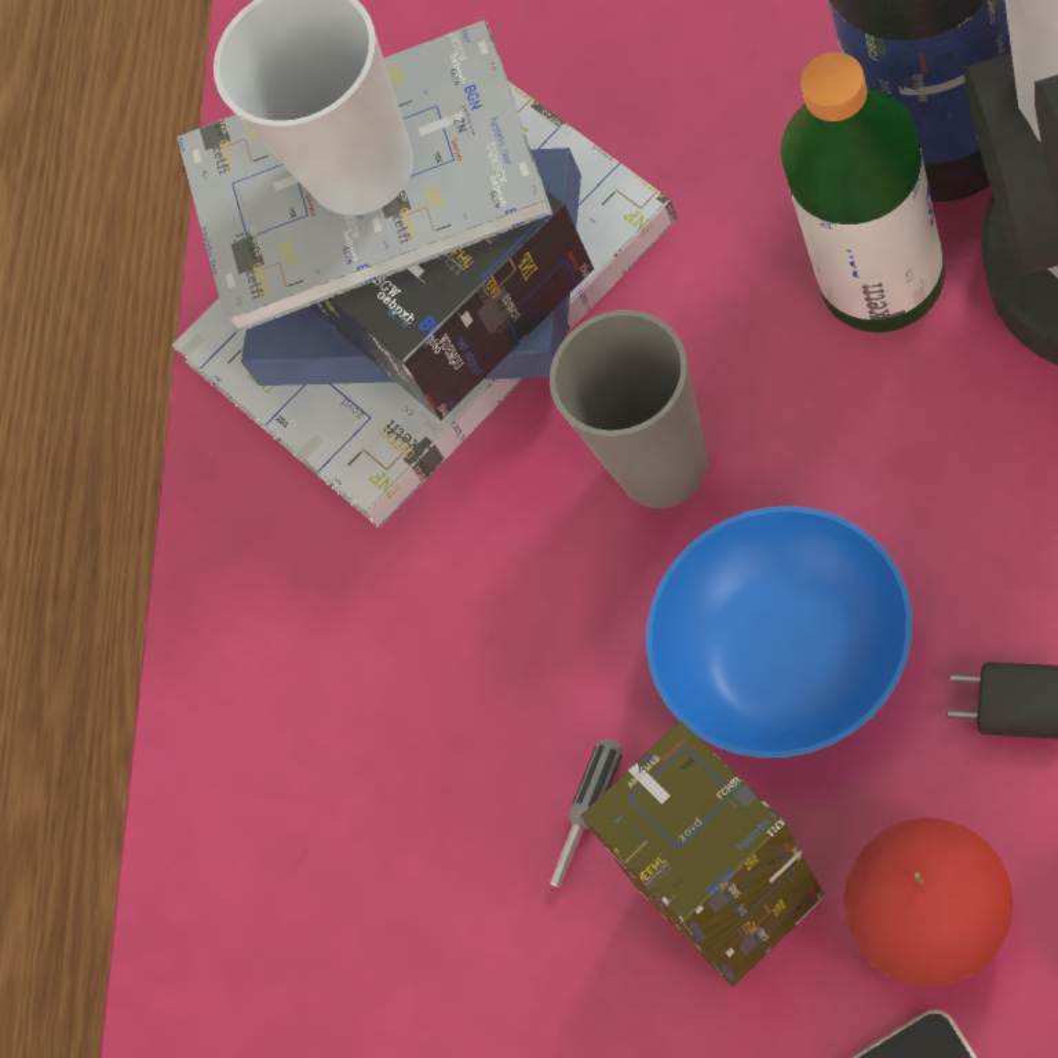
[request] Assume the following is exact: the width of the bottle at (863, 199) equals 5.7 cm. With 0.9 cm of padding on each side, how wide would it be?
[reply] 7.5 cm
